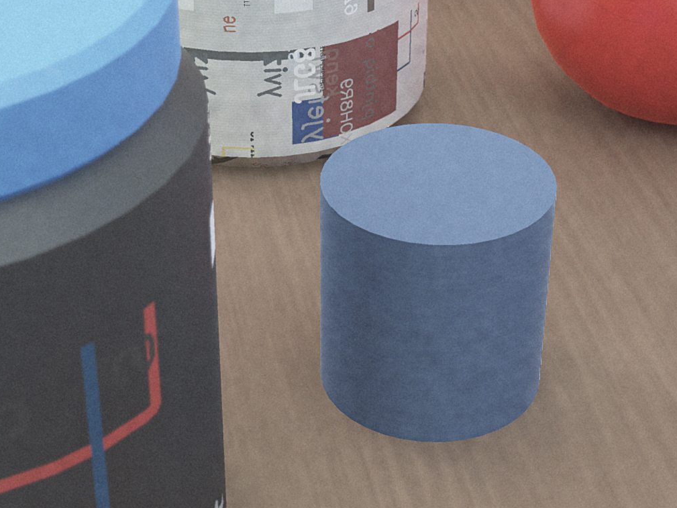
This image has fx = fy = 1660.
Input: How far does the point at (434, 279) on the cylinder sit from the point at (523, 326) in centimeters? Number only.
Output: 2.2
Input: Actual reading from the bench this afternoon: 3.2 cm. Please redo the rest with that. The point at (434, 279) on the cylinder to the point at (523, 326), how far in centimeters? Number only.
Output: 3.2
